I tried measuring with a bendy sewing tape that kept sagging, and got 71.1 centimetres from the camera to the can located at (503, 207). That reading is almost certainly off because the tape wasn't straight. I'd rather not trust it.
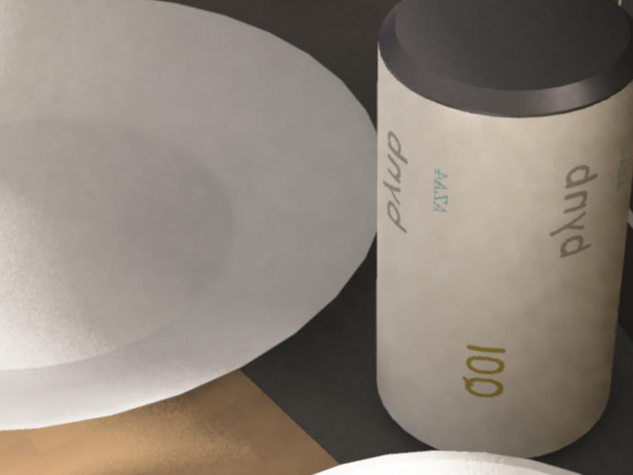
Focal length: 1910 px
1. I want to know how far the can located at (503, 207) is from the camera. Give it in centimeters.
roughly 46.4 centimetres
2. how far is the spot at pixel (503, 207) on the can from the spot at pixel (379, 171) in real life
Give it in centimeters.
roughly 4.2 centimetres
